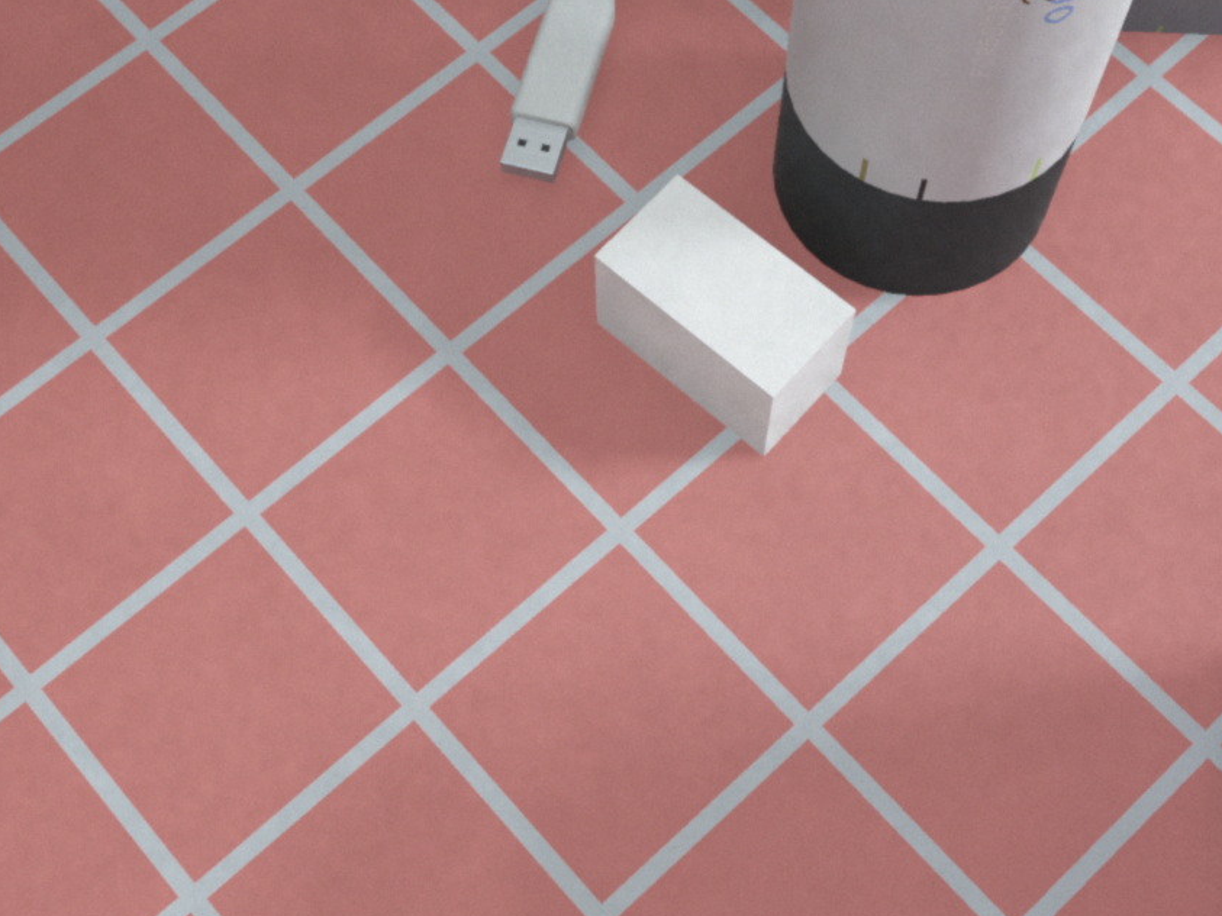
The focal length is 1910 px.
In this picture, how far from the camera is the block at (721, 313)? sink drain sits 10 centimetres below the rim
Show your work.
Physical size ≈ 5.2 cm
Edge pixels: (621, 232), (821, 392)
Apparent size = √((821 − 621)² + (392 − 232)²) = 256 px
Distance = focal length × physical size / apparent size = 1910 × 5.2 / 256 = 38.8 cm
